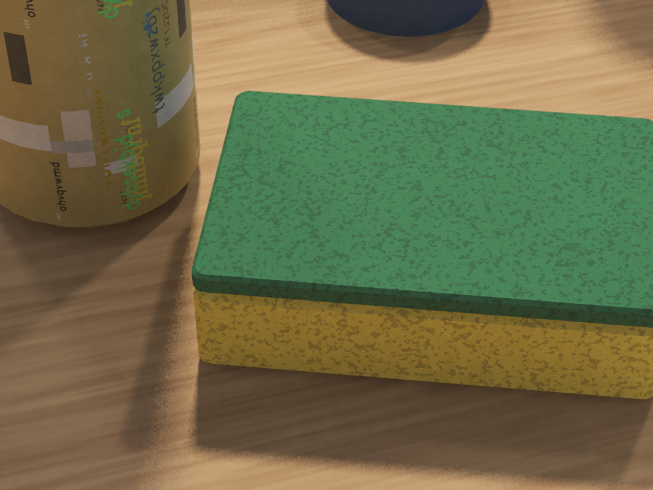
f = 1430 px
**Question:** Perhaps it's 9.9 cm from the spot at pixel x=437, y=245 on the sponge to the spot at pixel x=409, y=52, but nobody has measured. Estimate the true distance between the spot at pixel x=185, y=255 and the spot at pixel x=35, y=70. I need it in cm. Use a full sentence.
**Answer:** Measured point to point, the spot at pixel x=185, y=255 and the spot at pixel x=35, y=70 are 6.7 cm apart.

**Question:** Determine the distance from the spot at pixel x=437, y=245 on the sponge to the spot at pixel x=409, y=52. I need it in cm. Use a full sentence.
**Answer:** The vector from the spot at pixel x=437, y=245 on the sponge to the spot at pixel x=409, y=52 has a length of 12.9 cm.

